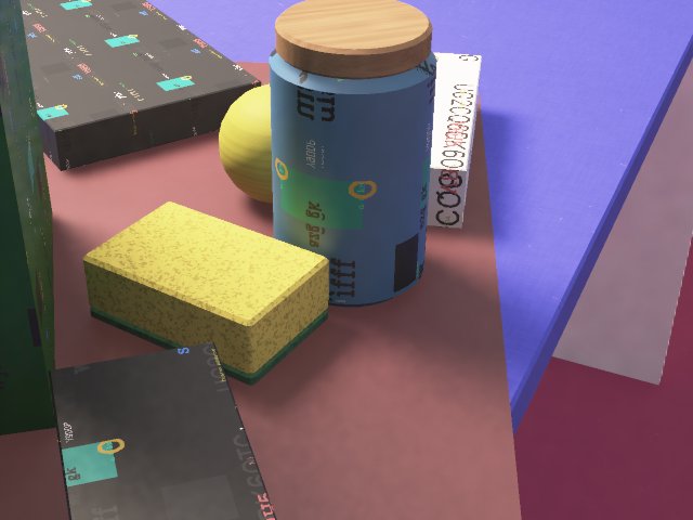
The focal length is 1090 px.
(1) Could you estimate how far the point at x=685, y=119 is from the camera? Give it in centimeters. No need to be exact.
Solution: 134 centimeters
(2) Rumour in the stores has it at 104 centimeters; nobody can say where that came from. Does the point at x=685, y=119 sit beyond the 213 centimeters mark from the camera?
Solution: No
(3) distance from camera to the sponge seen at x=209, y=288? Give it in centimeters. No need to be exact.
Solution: 52 centimeters
